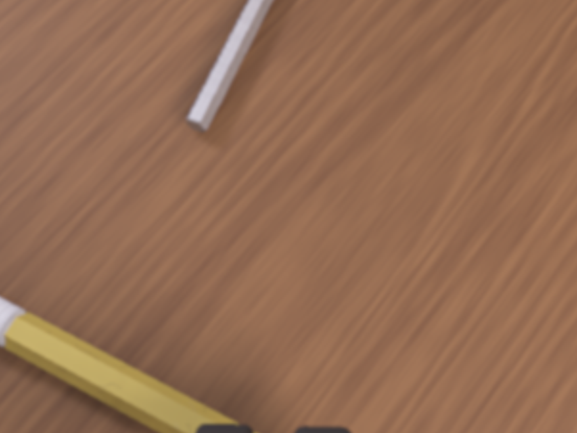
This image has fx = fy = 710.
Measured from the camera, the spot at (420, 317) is 134 millimetres away.
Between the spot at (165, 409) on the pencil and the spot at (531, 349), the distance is 67 millimetres.
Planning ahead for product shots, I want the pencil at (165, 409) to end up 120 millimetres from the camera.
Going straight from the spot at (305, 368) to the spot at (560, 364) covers 46 millimetres.
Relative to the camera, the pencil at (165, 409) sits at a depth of 122 millimetres.
